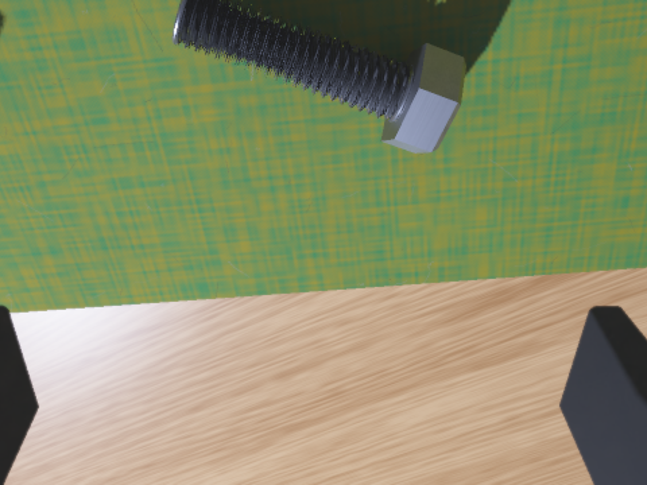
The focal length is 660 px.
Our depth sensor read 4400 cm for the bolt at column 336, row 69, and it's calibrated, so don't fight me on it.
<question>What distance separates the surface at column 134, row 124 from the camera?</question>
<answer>24 cm</answer>
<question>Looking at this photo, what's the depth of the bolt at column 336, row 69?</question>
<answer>Roughly 20.1 cm. The 4400 cm figure must have the wrong number or unit.</answer>
